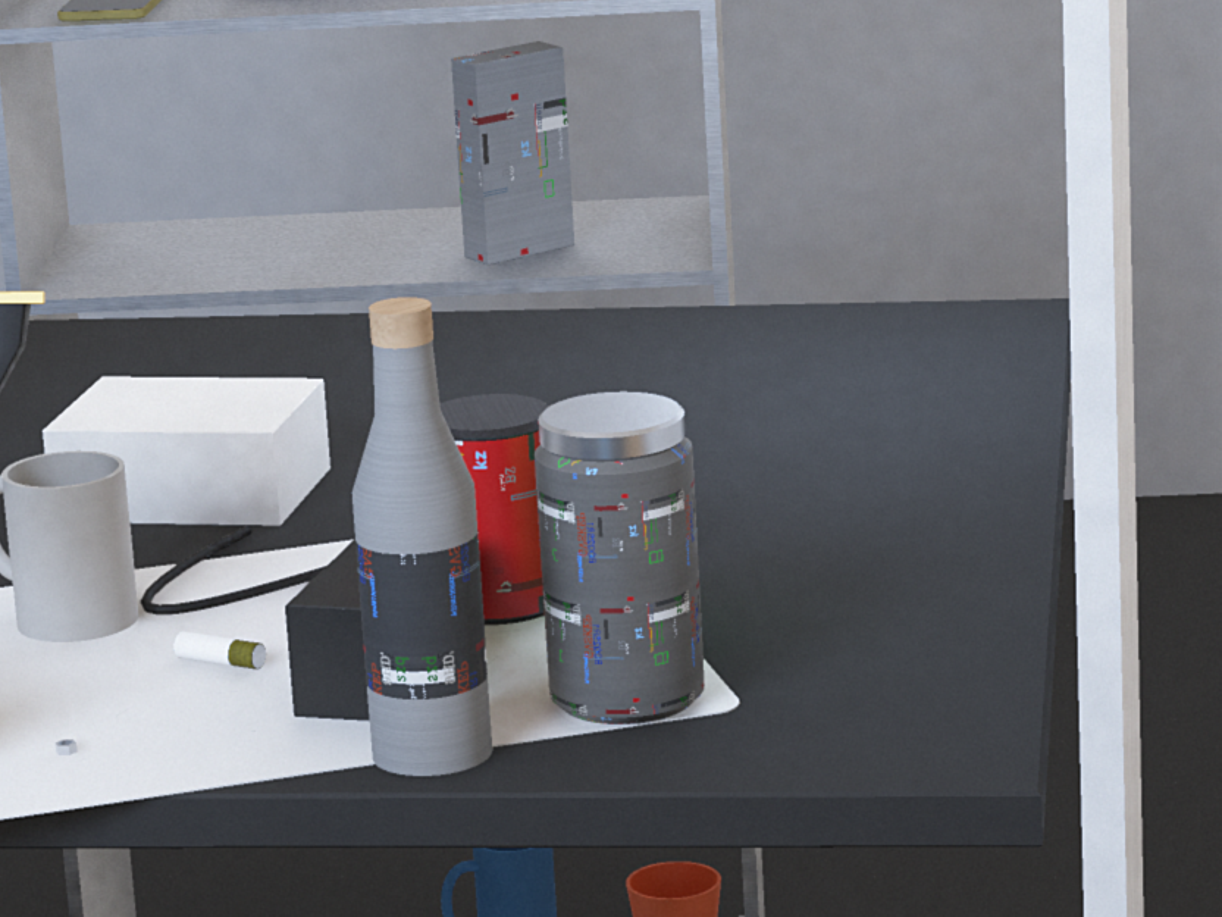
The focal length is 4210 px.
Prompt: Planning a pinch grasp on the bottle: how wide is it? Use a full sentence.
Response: Measured across, the bottle comes to 6 centimeters.

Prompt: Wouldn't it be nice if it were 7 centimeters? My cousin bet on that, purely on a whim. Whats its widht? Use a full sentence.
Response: The bottle has a width of 6 centimeters.

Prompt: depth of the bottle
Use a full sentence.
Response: The bottle sits 204 centimeters from the camera.

